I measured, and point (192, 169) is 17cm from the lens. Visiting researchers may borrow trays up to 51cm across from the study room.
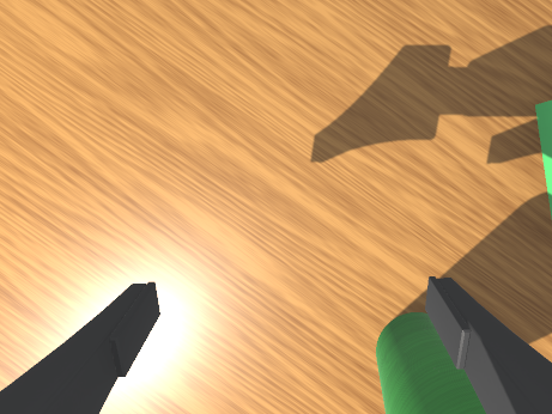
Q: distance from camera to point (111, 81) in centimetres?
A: 17cm.
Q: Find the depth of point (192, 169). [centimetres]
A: 17cm.
